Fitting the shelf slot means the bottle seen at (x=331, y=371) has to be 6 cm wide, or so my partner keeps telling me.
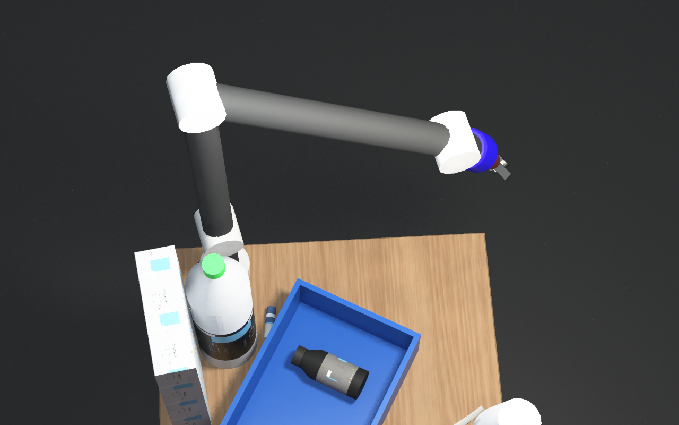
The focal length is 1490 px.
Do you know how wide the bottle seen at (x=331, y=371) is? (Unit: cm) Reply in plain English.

Approximately 4 cm.

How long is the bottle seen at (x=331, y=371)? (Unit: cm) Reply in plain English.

I make the bottle seen at (x=331, y=371) about 11 cm.

